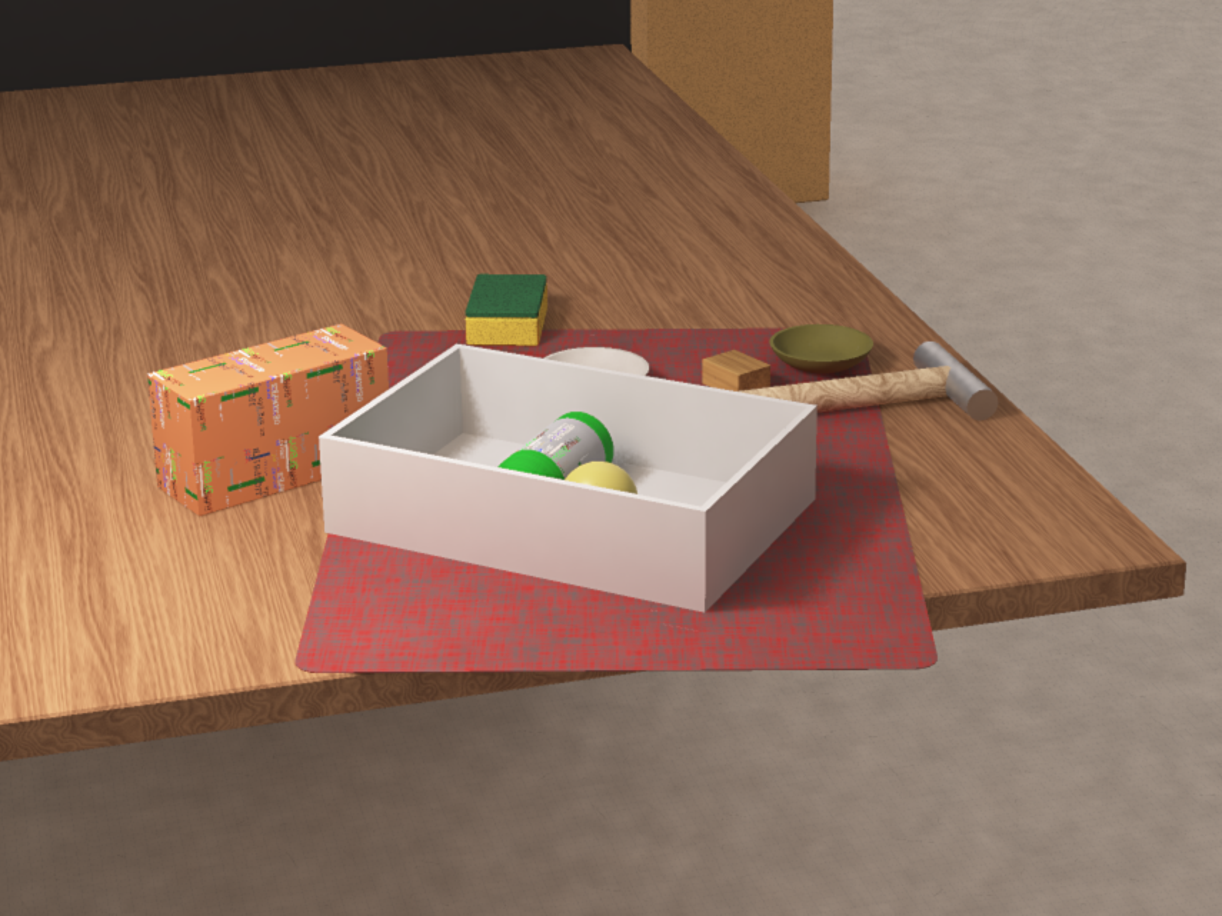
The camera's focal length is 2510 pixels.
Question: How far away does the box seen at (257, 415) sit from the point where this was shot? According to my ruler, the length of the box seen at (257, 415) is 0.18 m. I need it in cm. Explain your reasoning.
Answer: True size ≈ 18.0 cm (as stated)
Edge pixels: (155, 449), (388, 389)
Size in the image = √((388 − 155)² + (449 − 389)²) = 241 px
Distance from the camera = focal length × true size ÷ size in the image = 2510 × 18.0 ÷ 241 = 187.5 cm
